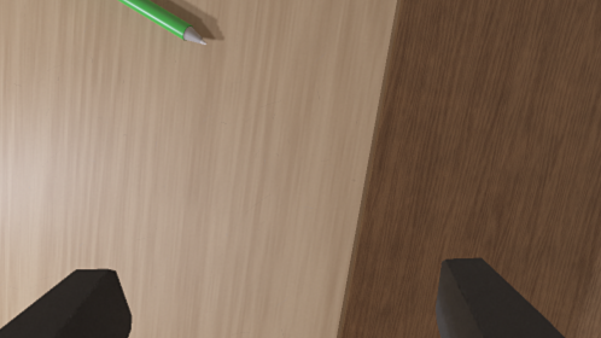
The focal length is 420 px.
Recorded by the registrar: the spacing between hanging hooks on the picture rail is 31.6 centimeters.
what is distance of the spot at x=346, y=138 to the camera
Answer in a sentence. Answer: It's about 25.7 centimeters away.
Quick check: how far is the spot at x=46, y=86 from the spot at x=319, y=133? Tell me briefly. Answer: 20.1 centimeters
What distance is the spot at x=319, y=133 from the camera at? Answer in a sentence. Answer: It's about 26.1 centimeters away.
